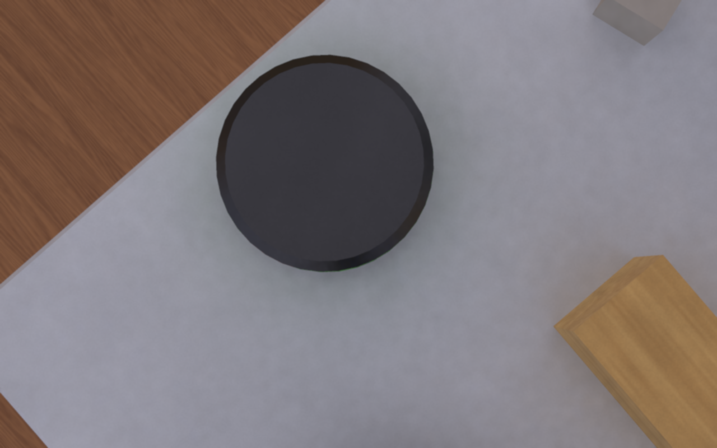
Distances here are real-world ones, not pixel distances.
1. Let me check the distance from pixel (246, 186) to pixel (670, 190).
About 17.7 centimeters.
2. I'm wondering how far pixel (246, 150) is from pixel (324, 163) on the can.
About 3 centimeters.
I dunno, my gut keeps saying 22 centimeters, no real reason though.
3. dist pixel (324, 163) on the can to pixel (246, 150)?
About 3 centimeters.
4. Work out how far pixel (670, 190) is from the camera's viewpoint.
About 49.6 centimeters.
